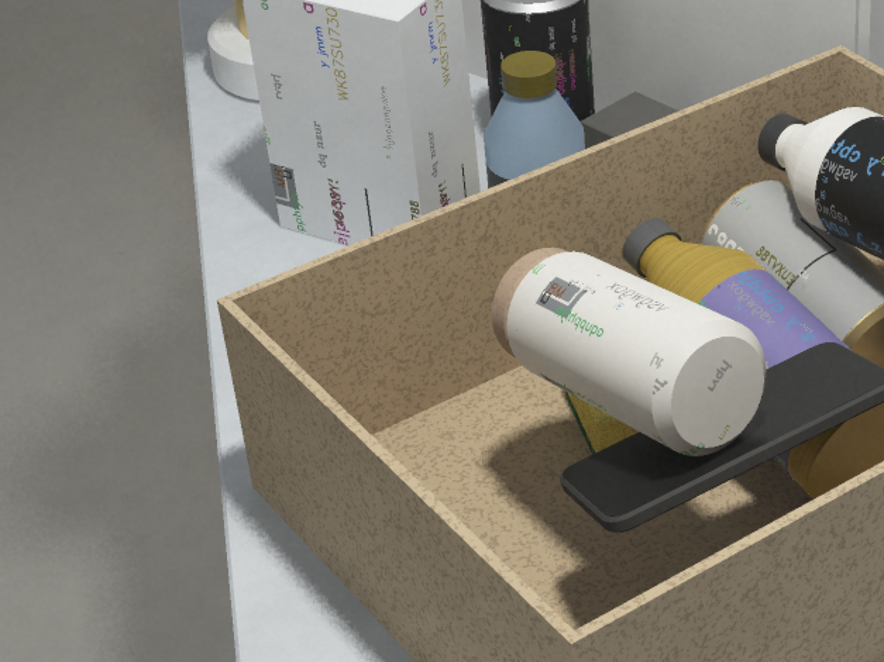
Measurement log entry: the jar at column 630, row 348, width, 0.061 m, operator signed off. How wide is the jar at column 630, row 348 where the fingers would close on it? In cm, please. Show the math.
Physical span = 6.1 cm (your figure)
There's nothing to calculate: the width is 6.1 cm.
